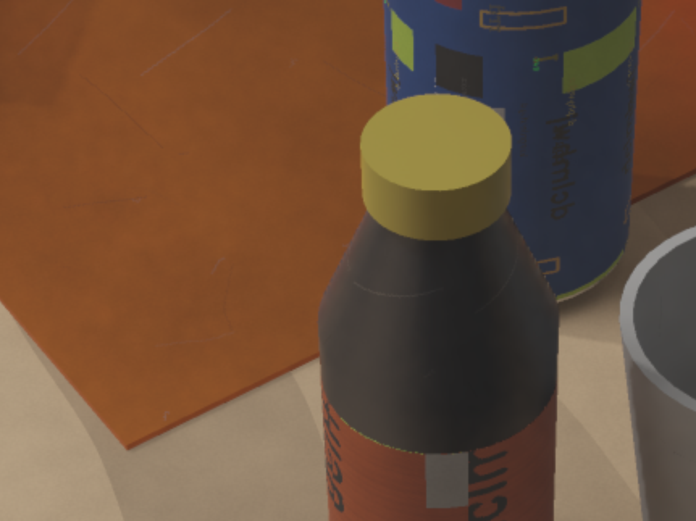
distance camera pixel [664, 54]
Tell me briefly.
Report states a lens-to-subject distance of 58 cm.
58 cm, as you mentioned.
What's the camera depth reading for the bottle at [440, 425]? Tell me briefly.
The camera is 39.5 cm from the bottle at [440, 425].
